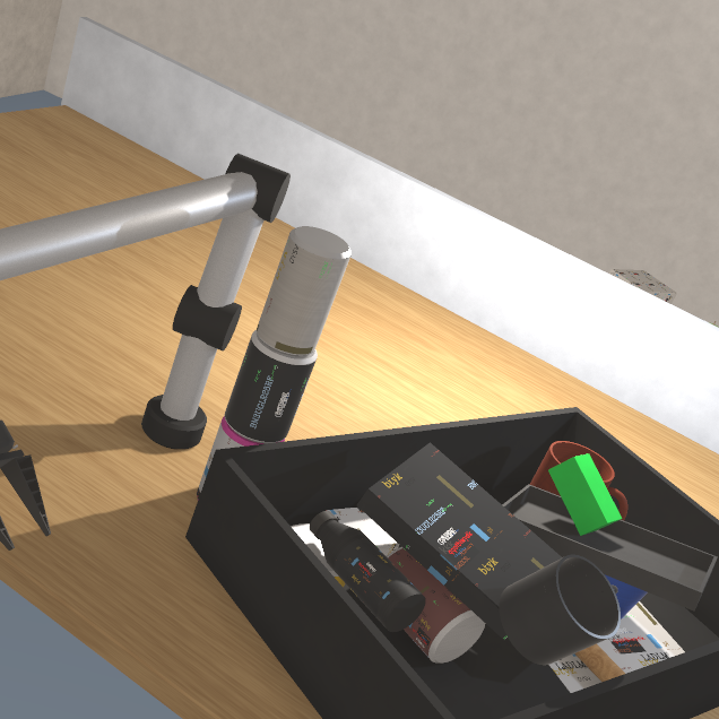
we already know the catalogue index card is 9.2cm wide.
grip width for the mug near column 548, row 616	8.2cm.
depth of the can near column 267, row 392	116.7cm.
